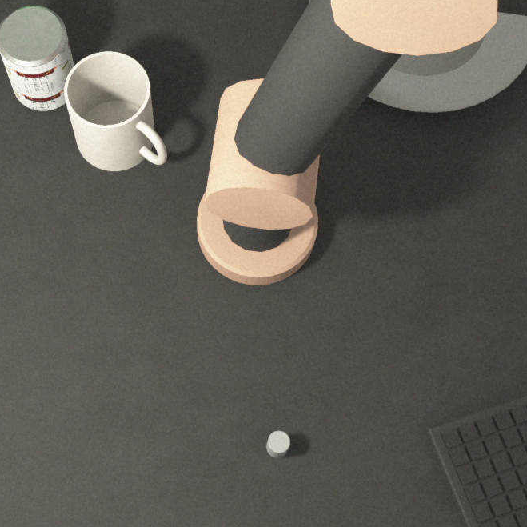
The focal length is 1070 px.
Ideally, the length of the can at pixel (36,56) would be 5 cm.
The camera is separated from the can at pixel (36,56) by 112.2 cm.
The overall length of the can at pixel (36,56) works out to 12.1 cm.
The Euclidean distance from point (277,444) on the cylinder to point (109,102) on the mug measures 43.2 cm.
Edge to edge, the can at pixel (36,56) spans 7 cm.
